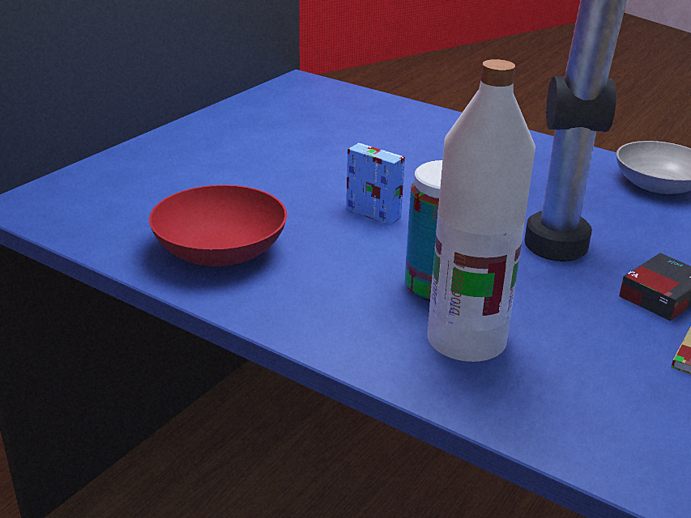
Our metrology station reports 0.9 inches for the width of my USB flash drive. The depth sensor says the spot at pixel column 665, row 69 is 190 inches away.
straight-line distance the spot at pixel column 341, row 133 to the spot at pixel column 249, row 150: 8.5 inches
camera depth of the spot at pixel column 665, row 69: 190 inches
